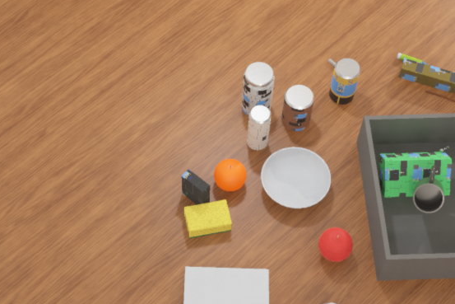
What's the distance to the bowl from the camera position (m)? It's about 2.22 metres away.
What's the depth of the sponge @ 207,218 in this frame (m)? About 2.12 metres.
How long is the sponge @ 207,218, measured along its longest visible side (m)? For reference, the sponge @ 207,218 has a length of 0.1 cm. Roughly 0.1 metres. The 0.1 cm figure must have the wrong number or unit.
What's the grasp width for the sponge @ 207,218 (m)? Just about 0.07 metres.
